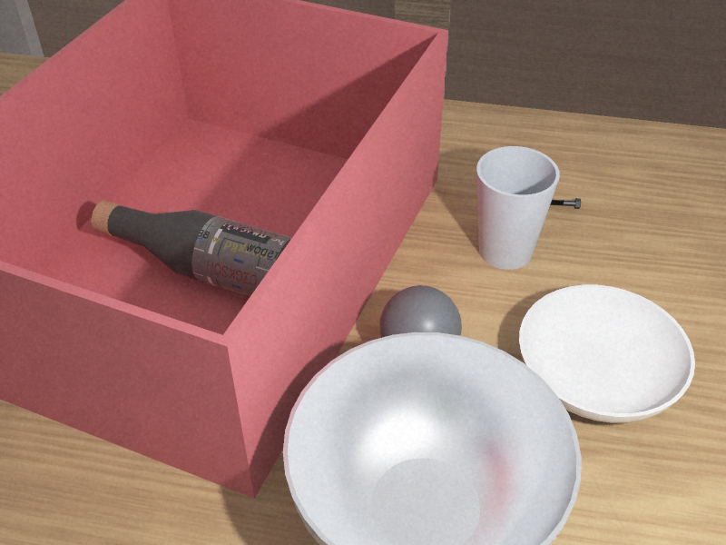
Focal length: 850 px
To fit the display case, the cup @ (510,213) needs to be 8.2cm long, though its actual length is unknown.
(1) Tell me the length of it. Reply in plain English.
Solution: 10.9cm end to end.
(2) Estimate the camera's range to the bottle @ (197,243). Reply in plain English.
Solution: 72.9cm from the camera.
